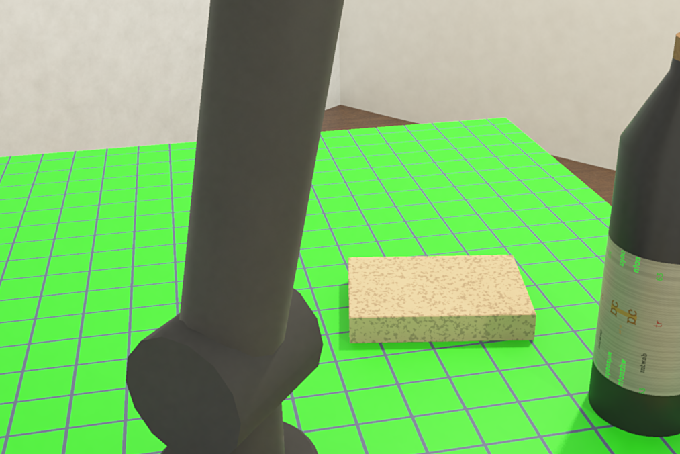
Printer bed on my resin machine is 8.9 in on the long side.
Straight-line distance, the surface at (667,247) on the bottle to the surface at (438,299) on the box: 10.3 in.
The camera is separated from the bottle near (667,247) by 24.5 in.
